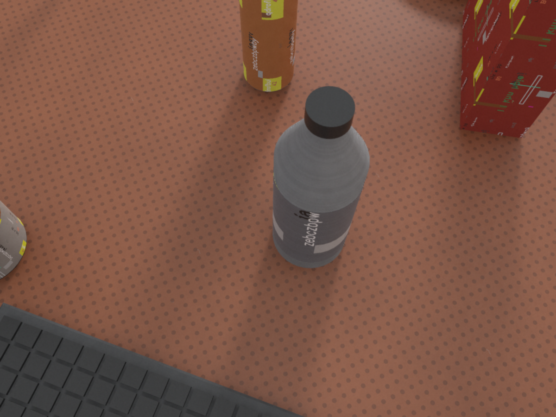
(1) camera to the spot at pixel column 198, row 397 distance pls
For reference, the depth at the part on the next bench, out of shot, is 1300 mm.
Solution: 422 mm
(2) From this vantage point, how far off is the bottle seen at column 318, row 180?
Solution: 354 mm
